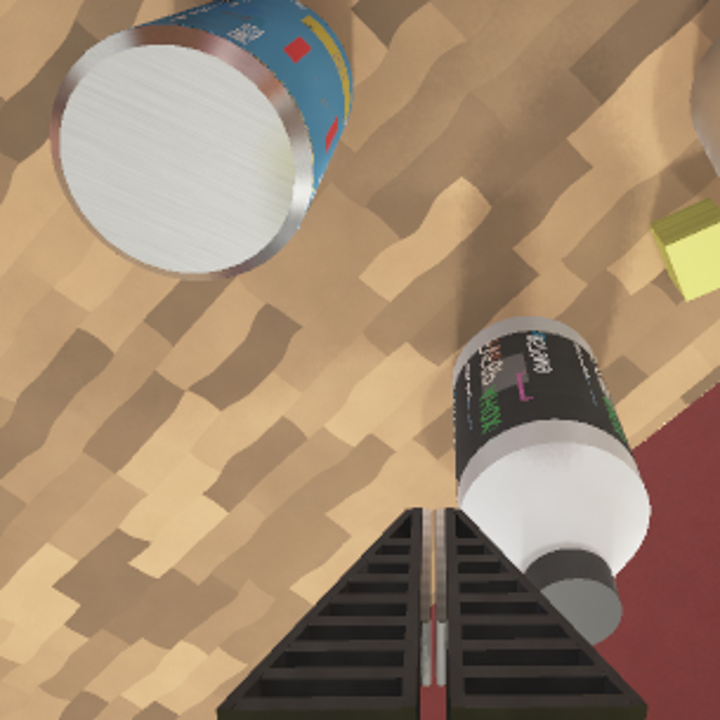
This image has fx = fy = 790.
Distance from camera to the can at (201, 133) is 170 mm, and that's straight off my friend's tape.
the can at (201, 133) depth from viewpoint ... 170 mm
